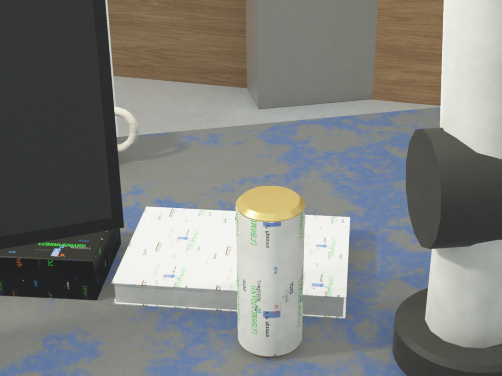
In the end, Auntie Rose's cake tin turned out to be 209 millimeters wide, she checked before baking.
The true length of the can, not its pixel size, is 139 millimeters.
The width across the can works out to 52 millimeters.
